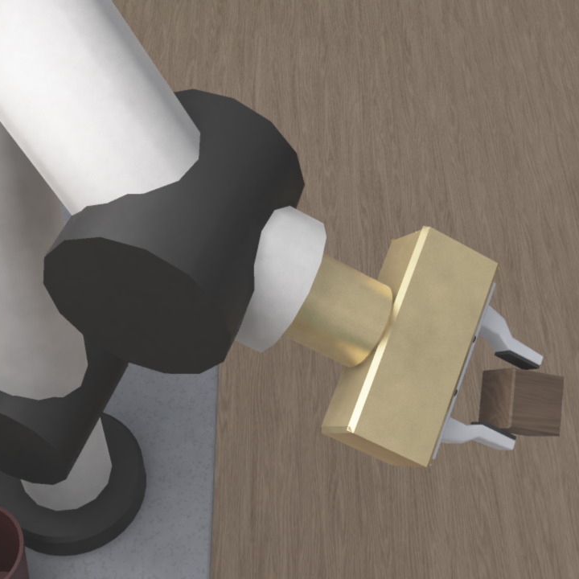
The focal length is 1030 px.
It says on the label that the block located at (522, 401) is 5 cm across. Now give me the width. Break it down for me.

Physical span = 5.0 cm (your figure)
So the width is 5.0 cm.
